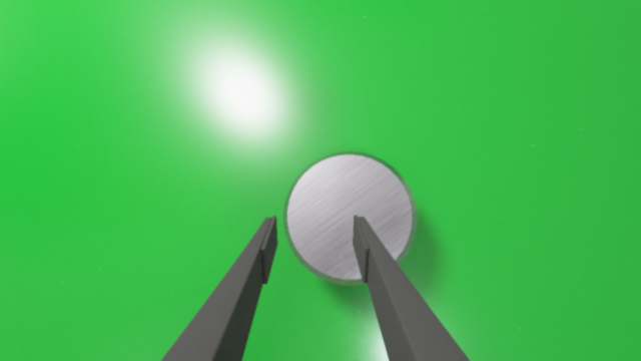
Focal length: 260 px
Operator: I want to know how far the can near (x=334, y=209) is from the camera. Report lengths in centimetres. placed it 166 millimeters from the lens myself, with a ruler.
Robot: 16.6 centimetres
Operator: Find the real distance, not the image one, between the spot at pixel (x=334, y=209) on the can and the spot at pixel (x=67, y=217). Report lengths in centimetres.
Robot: 24.4 centimetres
